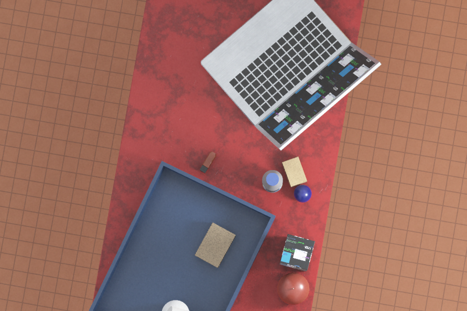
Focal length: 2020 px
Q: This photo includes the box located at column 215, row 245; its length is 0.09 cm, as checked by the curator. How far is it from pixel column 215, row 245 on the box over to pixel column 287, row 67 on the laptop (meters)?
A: 0.46 meters
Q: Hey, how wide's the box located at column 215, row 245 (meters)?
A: 0.06 meters
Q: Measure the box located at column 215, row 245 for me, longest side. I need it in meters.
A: That 0.09 cm doesn't fit this picture. I'd estimate 0.09 meters.
